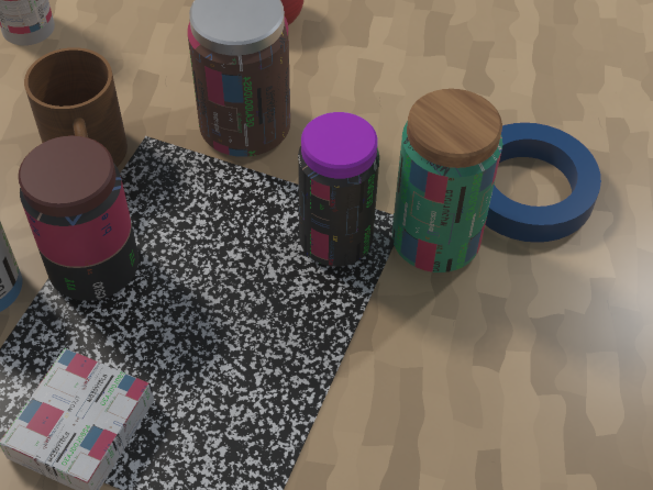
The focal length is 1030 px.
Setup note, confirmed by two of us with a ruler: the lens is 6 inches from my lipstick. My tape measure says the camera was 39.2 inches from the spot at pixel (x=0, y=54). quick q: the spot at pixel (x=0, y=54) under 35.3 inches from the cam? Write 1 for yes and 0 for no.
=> 0
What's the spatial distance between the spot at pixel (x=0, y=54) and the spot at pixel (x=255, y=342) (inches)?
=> 16.3 inches
